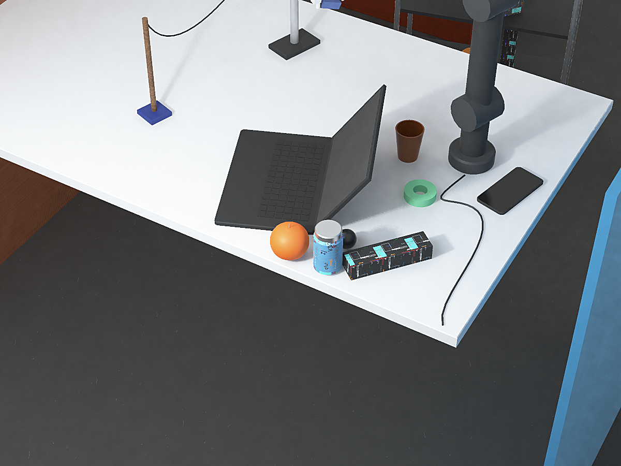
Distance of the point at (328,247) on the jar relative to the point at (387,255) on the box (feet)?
0.4 ft.
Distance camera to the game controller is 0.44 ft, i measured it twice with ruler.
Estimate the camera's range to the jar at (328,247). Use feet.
8.1 ft.
